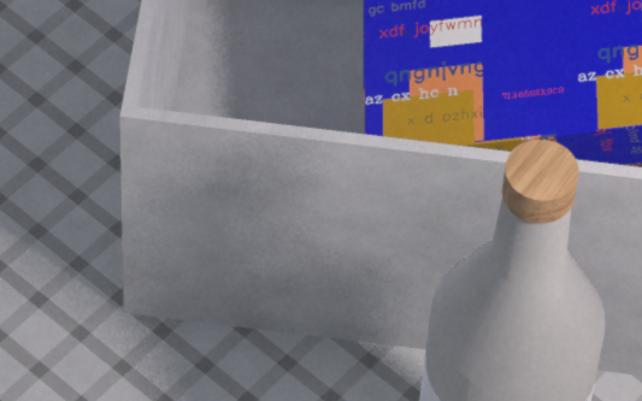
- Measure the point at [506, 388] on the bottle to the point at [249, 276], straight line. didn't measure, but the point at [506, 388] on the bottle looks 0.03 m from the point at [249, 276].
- 0.23 m
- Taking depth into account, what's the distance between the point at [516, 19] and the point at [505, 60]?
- 0.02 m
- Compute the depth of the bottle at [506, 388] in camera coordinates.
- 1.45 m
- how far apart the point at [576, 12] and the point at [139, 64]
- 0.21 m
